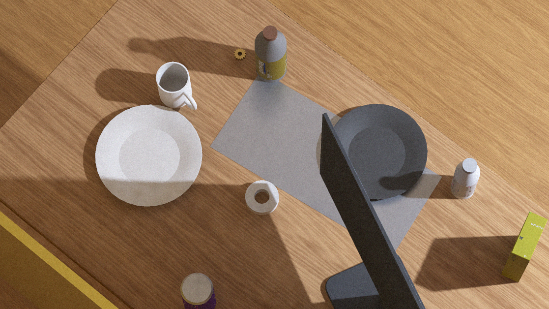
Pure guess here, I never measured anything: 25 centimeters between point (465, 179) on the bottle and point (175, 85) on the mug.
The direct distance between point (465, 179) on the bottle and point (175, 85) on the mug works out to 66 centimeters.
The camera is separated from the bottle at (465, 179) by 348 centimeters.
